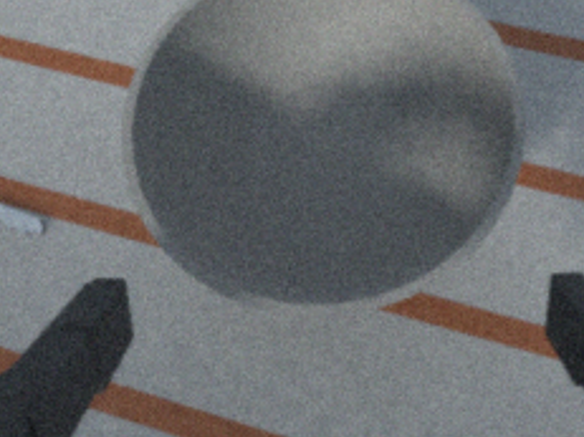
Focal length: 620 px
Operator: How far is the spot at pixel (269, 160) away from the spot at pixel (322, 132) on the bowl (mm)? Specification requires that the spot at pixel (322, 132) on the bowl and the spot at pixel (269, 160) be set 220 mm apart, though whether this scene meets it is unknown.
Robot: 21 mm
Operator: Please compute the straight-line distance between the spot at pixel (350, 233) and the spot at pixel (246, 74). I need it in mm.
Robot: 67 mm
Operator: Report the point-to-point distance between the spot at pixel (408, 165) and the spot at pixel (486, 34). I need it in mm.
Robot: 53 mm
